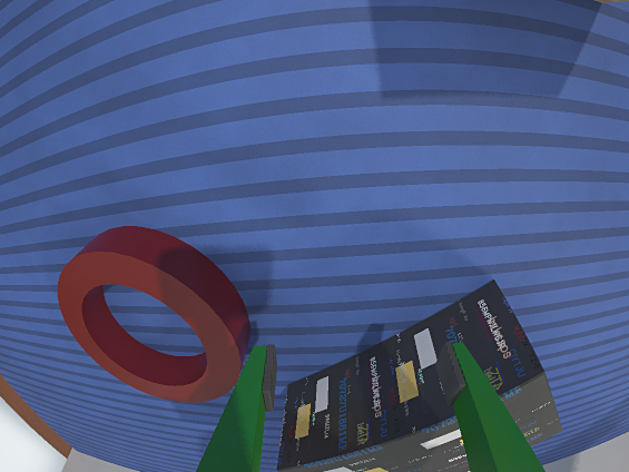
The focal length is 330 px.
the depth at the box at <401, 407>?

129 millimetres

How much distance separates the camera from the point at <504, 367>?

109 millimetres

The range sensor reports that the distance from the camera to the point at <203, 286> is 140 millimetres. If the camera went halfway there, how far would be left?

70 millimetres

